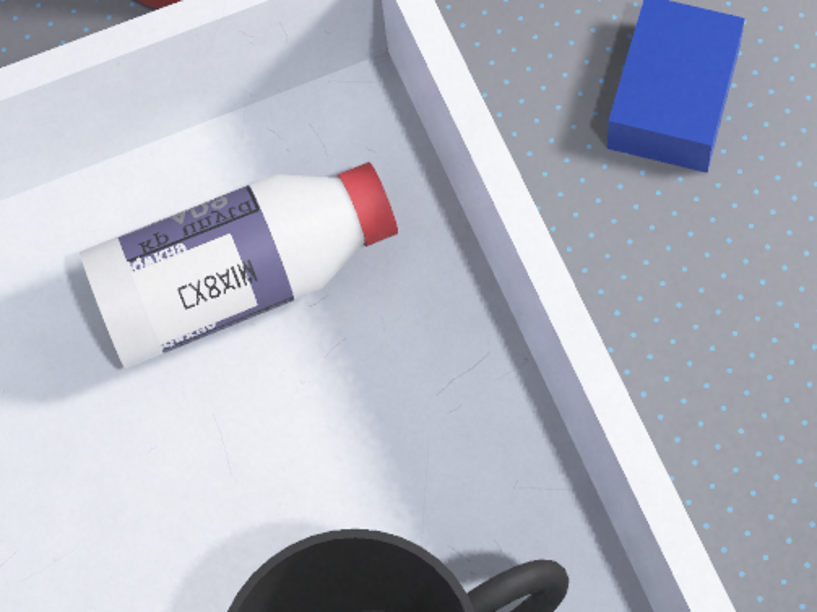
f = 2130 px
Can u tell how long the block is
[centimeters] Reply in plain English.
Maybe 6.5 centimetres.

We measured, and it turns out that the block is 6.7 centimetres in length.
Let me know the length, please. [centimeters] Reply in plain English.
6.7 centimetres end to end.

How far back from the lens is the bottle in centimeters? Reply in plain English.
The depth is 80.9 centimetres.

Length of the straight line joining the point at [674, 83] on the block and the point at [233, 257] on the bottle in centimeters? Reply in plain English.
19.5 centimetres

